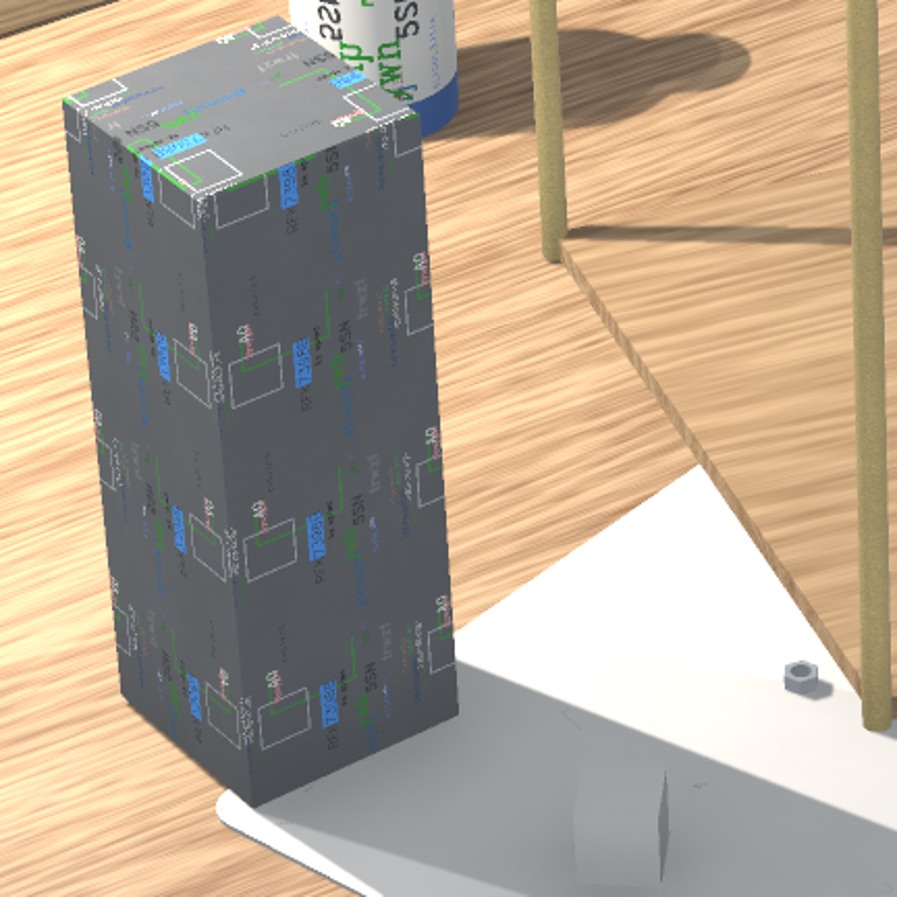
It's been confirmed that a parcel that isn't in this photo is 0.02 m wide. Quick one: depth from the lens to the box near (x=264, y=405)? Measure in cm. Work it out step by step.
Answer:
Real size ≈ 10.1 cm
Edge pixels: (96, 428), (437, 394)
Size in the image = √((437 − 96)² + (428 − 394)²) = 343 px
Focal length ≈ 6430 px
Depth = focal length × real size / size in the image = 6430 × 10.1 / 343 = 189.3 cm
